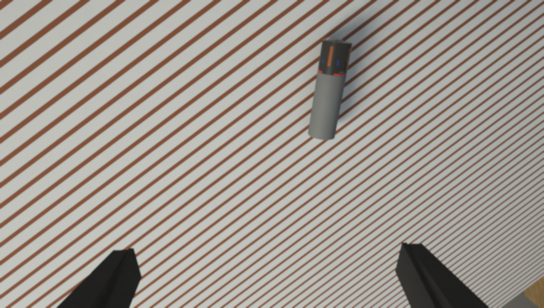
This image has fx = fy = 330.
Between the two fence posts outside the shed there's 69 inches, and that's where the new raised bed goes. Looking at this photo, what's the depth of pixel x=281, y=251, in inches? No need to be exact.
12
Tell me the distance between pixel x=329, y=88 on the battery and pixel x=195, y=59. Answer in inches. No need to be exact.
4
